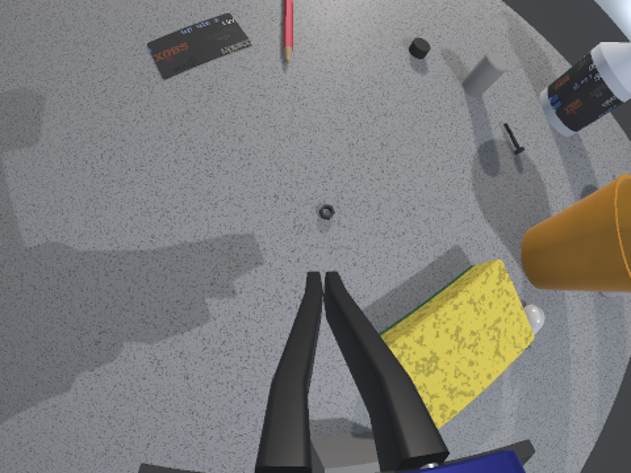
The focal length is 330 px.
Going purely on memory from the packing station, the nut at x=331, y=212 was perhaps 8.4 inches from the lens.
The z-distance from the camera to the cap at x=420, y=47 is 11.1 inches.
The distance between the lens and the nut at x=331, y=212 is 9.4 inches.
